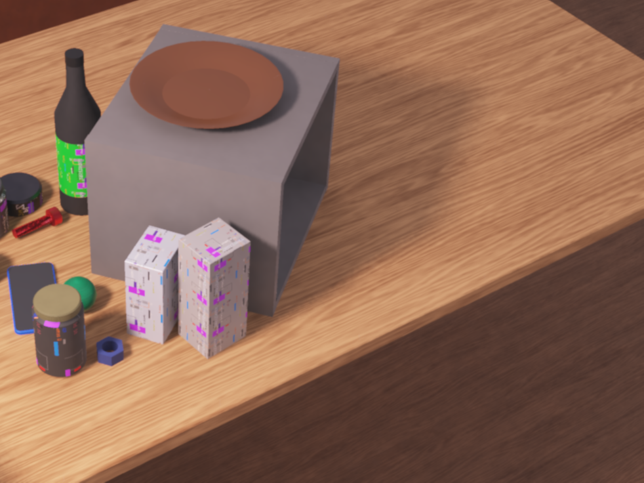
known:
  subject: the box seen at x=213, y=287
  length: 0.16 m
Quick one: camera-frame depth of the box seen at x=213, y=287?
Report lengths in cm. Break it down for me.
Actual span ~ 16.0 cm (your figure)
Opposite edges: (214, 220), (214, 355)
Span in the image = 355 - 220 = 135 px
Focal length ~ 1360 px
Depth = focal length * actual span / span in the image = 1360 * 16.0 / 135 = 161.2 cm
